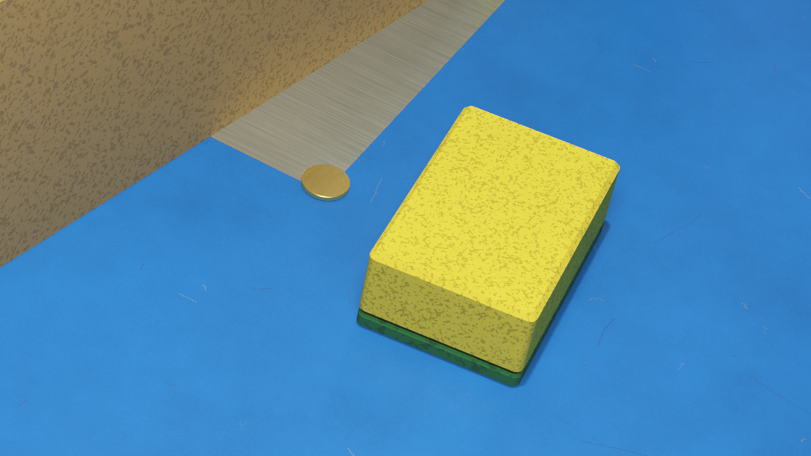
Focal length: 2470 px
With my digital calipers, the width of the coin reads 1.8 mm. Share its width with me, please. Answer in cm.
Roughly 1.8 centimetres. The 1.8 mm figure must have the wrong number or unit.
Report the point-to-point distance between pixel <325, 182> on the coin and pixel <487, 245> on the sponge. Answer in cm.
8.5 centimetres
